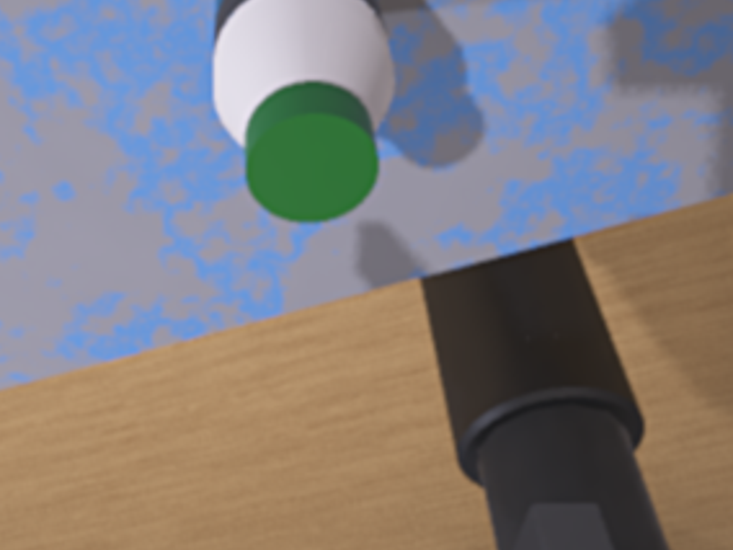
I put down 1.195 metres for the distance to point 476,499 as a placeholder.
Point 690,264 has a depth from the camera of 1.455 metres.
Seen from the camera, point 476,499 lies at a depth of 1.878 metres.
